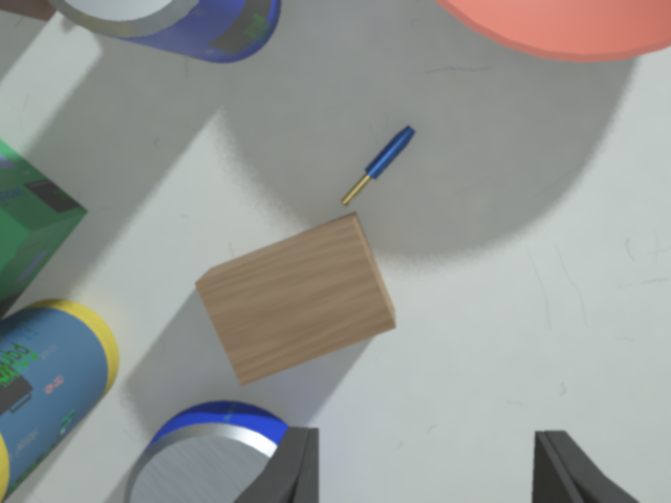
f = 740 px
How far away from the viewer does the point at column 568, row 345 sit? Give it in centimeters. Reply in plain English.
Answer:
The z-distance from the camera to the point at column 568, row 345 is 34.7 centimetres.
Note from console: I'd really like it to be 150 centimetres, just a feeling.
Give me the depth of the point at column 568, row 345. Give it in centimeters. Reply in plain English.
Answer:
The scene depth at the point at column 568, row 345 is 34.7 centimetres.
